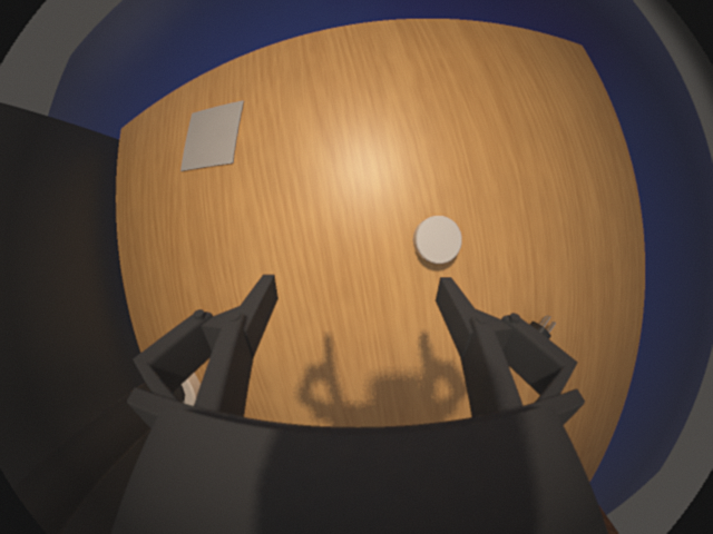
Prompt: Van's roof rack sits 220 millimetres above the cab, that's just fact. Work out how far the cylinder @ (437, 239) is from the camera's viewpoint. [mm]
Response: It's 226 millimetres away.

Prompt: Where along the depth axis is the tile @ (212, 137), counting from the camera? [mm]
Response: It's roughly 254 millimetres from the lens.

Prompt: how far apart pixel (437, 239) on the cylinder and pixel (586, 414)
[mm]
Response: Looks like 407 millimetres.

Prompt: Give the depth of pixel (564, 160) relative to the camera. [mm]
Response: It's about 223 millimetres away.

